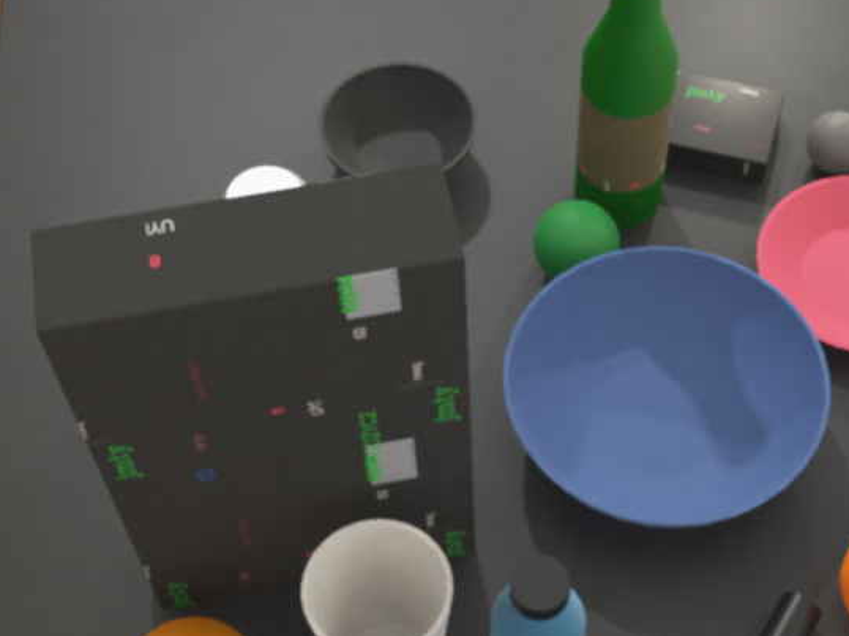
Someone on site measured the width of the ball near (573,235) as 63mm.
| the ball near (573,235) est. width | 63mm |
